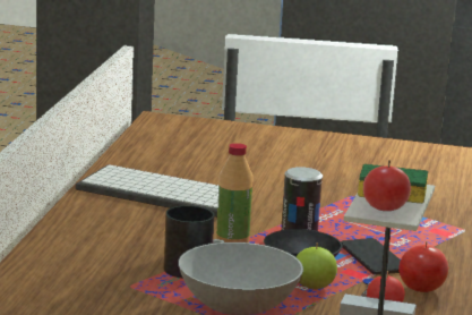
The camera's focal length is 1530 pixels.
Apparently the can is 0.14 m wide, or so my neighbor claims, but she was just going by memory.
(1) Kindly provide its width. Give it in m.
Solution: 0.06
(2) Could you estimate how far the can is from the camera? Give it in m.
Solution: 2.65
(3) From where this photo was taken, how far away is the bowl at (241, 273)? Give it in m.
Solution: 2.47
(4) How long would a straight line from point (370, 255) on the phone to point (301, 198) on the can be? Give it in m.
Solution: 0.16
